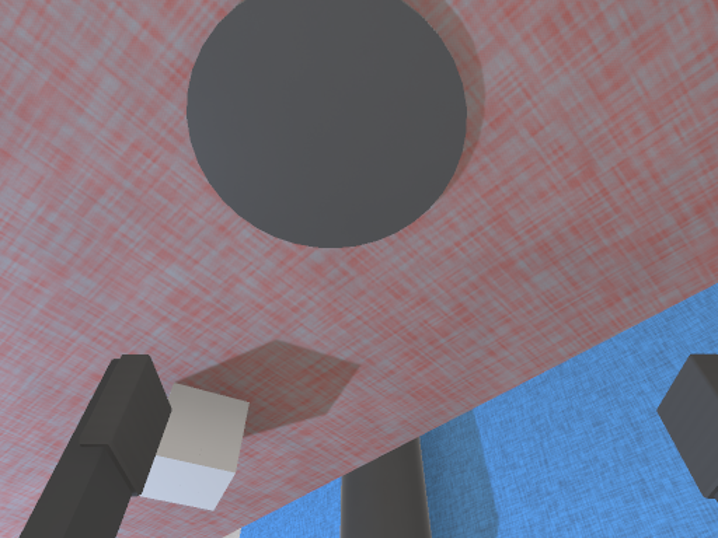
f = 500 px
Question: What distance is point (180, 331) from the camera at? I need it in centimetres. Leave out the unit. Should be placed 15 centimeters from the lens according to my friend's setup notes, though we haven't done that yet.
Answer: 23.5

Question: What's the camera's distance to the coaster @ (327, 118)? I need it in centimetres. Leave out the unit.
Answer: 16.8

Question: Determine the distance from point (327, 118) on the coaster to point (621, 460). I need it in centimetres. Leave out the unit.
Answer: 39.3

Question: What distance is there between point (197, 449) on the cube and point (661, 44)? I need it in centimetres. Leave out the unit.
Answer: 24.8

